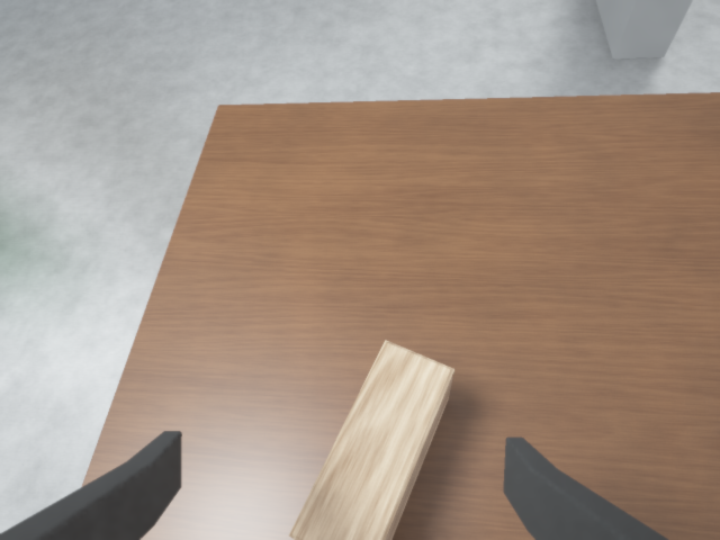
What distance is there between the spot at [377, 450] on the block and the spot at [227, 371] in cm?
11.3 centimeters.
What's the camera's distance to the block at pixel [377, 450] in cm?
18.4 centimeters.
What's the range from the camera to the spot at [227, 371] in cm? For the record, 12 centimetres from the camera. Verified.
12 centimeters.
